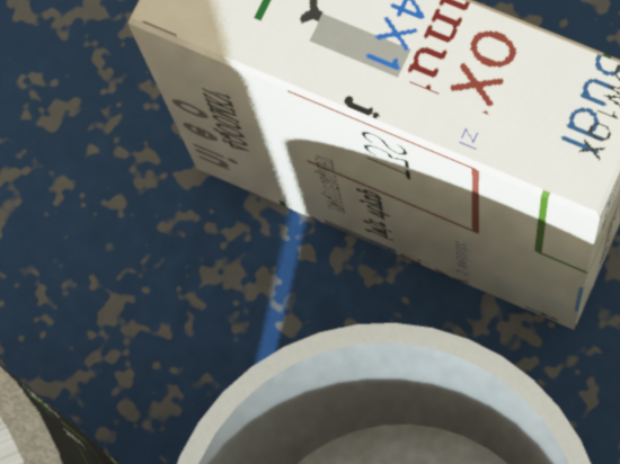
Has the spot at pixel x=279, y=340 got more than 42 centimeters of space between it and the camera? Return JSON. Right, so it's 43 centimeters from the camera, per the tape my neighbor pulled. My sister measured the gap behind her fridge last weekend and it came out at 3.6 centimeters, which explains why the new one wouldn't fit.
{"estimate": true}
